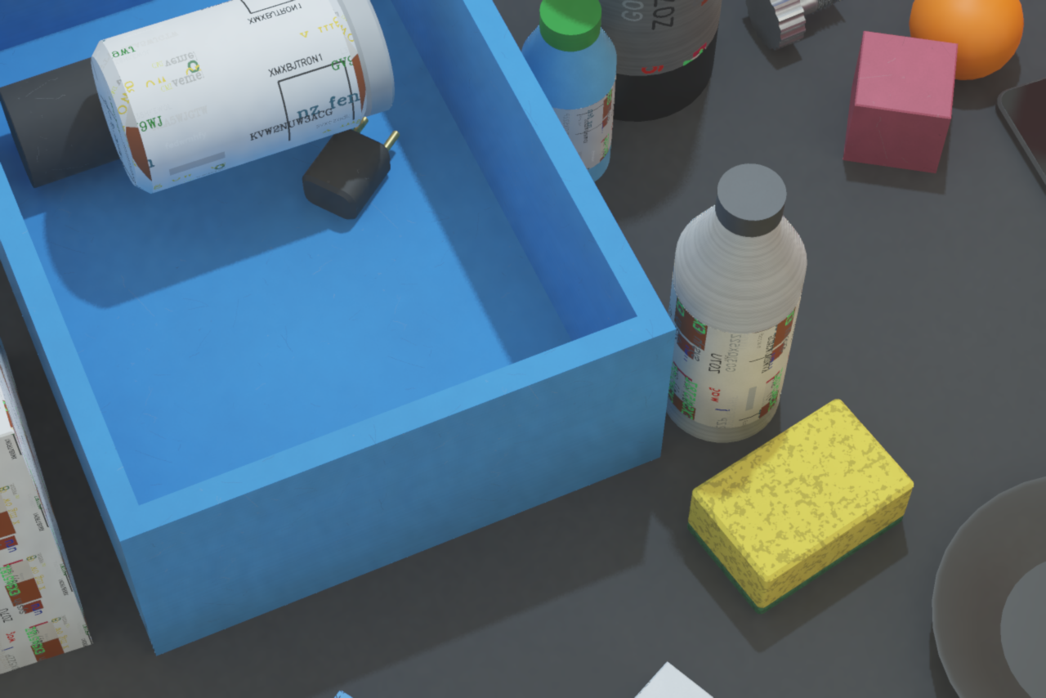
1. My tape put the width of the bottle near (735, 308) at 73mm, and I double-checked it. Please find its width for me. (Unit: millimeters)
73mm.
